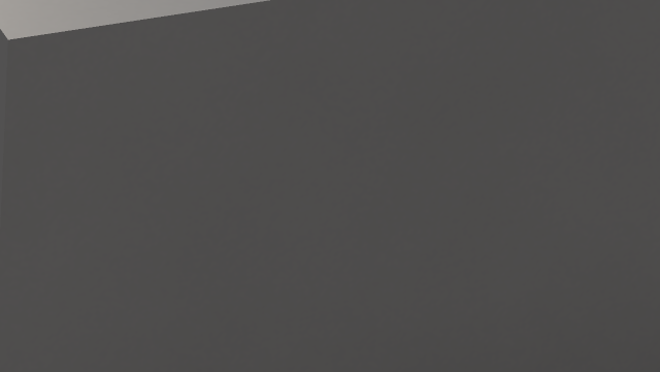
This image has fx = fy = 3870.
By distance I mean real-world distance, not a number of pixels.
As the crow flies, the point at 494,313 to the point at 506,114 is 3 cm.
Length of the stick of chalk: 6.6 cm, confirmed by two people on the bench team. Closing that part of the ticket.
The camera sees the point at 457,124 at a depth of 43 cm.
